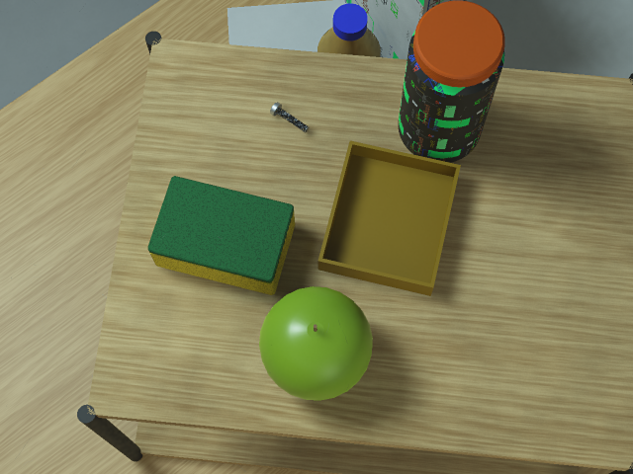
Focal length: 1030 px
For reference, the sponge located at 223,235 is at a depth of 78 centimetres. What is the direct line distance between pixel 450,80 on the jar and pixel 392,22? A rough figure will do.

approx. 34 centimetres

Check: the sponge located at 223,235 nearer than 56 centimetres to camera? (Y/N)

N

